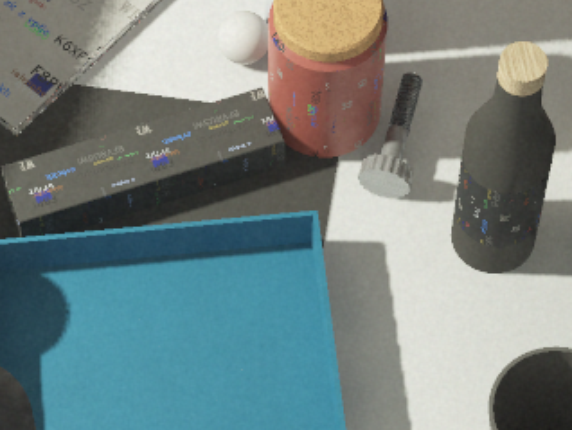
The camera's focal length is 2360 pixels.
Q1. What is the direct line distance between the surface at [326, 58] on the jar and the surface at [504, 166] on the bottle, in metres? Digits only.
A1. 0.15

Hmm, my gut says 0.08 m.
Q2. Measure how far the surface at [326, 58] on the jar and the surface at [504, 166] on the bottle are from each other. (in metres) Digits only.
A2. 0.15

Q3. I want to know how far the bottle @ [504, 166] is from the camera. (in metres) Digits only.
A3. 1.55

